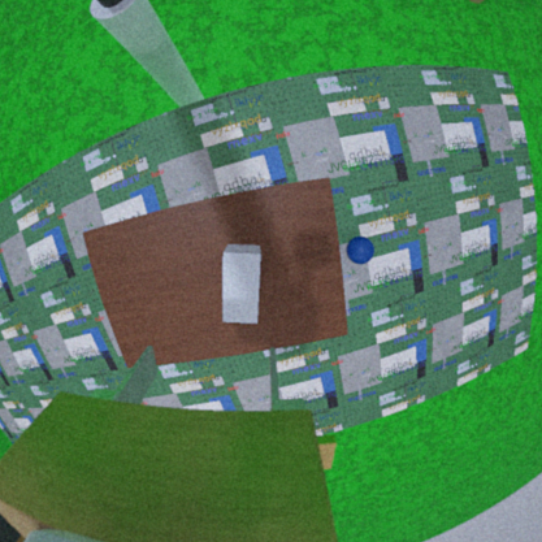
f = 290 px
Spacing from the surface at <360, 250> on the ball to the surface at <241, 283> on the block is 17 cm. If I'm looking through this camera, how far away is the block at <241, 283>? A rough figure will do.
37 cm

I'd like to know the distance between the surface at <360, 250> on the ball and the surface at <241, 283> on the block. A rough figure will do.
17 cm

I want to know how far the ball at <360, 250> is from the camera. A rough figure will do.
39 cm

